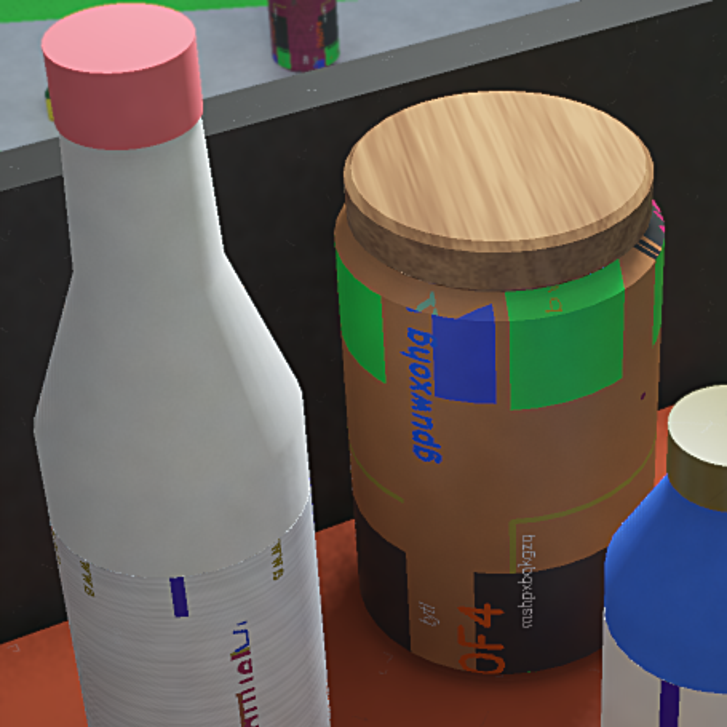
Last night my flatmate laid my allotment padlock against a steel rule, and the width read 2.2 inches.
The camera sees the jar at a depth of 20.5 inches.
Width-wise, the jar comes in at 3.3 inches.
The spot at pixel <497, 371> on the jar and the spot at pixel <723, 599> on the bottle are 3.7 inches apart.
